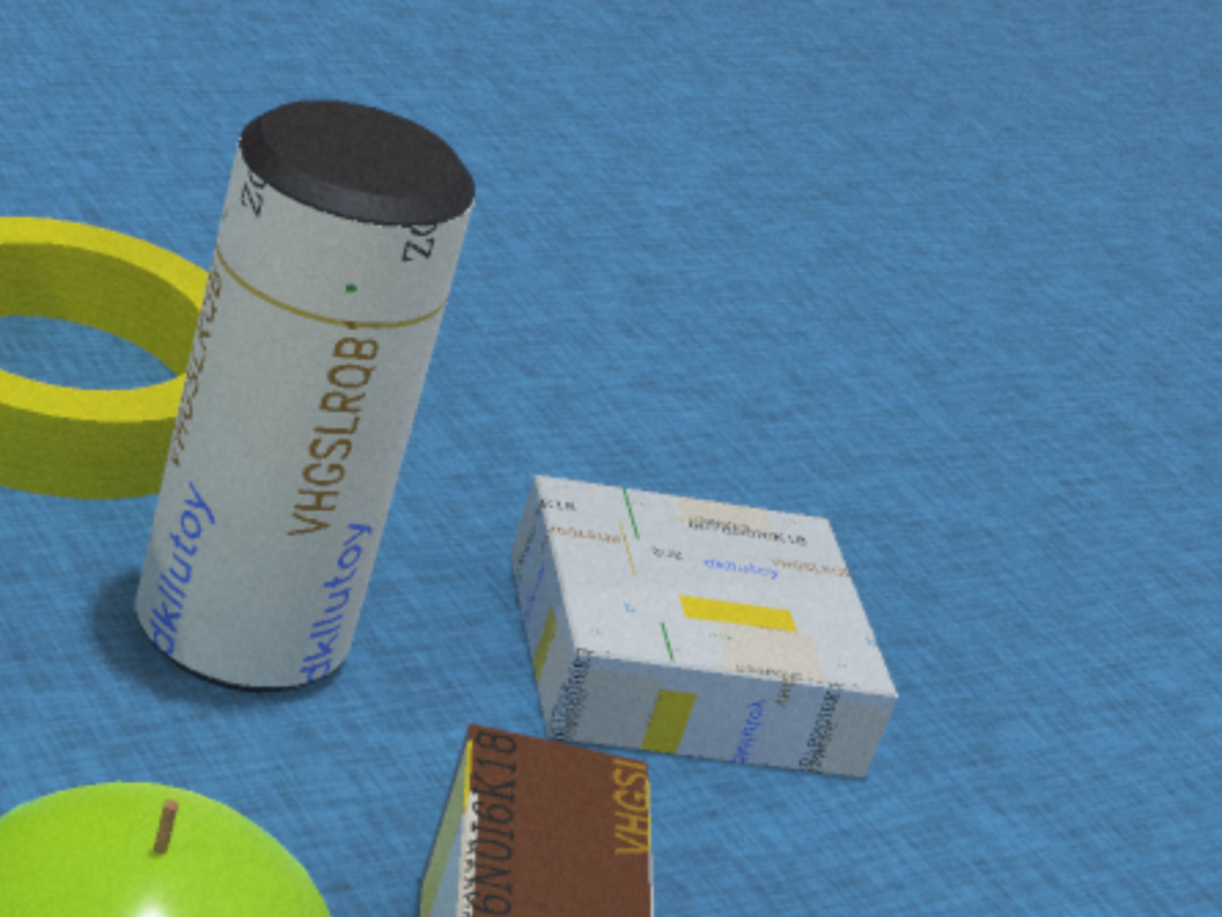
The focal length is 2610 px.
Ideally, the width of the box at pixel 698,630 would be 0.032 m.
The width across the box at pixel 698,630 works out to 0.091 m.
